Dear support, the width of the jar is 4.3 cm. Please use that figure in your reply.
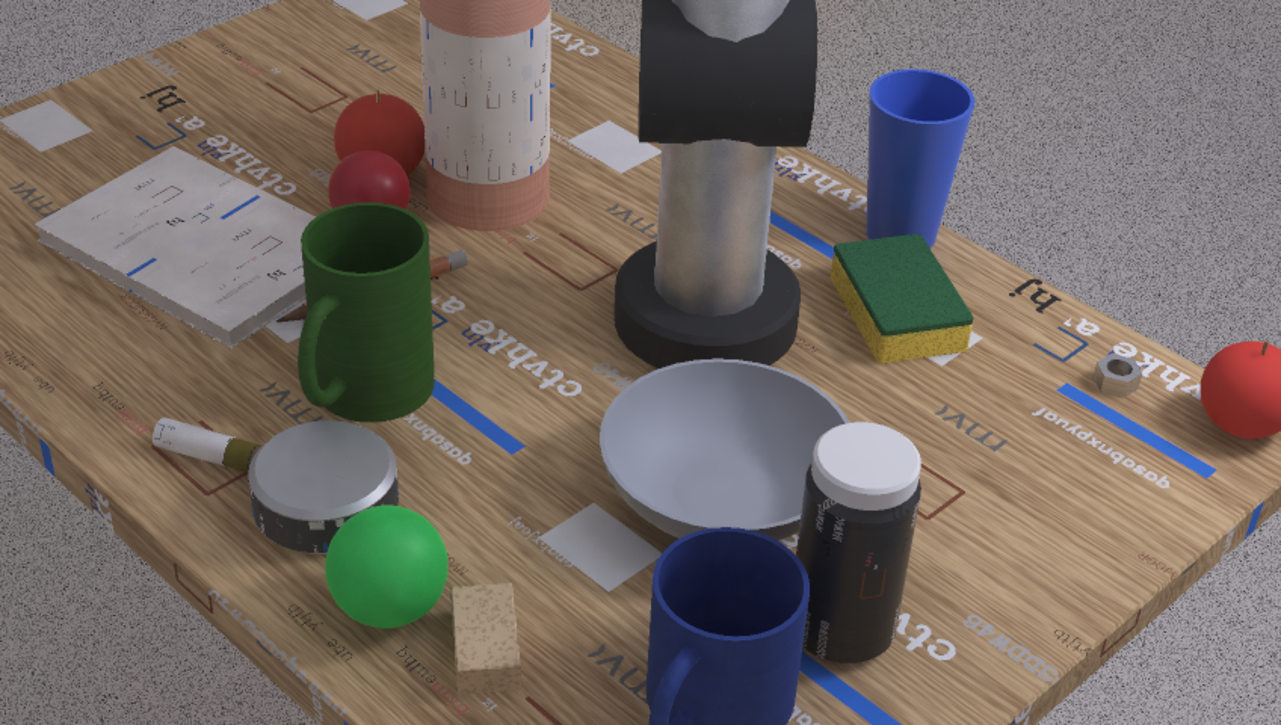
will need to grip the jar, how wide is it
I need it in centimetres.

4.3 cm

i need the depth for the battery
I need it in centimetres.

85.4 cm

